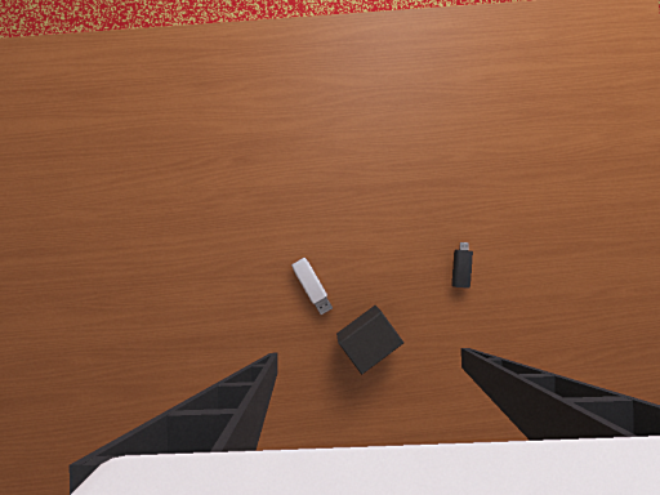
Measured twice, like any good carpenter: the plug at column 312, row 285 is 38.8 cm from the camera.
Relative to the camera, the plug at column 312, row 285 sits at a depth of 38.8 cm.
